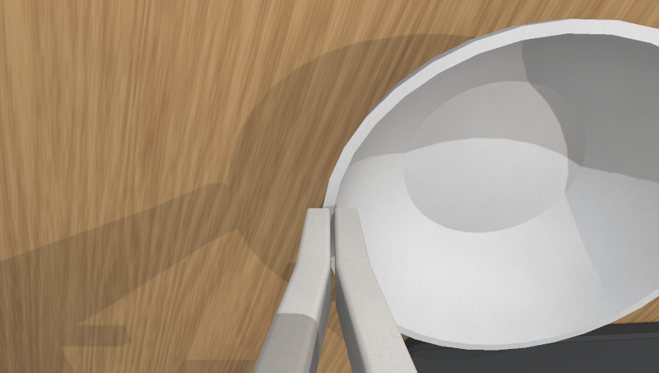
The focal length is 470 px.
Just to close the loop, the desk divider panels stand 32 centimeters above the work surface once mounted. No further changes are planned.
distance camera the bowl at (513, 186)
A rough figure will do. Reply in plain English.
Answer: Looks like 16 centimeters.
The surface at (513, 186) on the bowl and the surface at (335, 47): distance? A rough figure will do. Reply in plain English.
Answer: Close to 8 centimeters.
